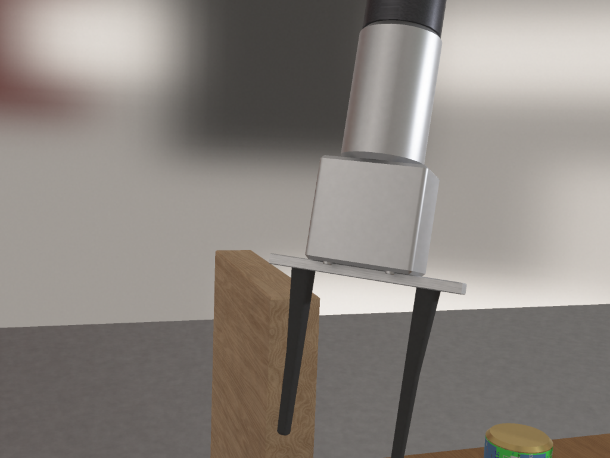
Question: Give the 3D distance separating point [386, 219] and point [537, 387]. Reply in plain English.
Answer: Measured in 3D, the distance from point [386, 219] to point [537, 387] is 3.796 meters.

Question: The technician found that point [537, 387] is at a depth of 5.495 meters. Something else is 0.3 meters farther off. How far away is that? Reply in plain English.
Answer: Going by the figure you gave, it's 5.795 meters.

